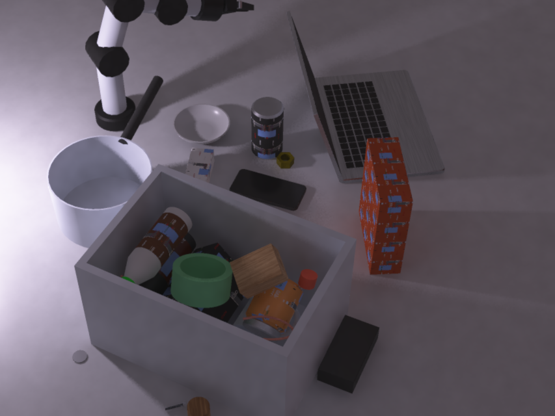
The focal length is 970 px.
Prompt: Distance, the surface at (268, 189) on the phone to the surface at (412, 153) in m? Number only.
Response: 0.3

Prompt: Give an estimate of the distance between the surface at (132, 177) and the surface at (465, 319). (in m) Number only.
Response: 0.7

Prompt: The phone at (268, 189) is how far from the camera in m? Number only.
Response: 2

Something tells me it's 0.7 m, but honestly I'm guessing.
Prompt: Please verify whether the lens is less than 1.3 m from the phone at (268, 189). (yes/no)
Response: No

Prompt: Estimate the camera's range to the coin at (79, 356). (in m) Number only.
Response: 1.7

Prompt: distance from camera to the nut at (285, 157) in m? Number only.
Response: 2

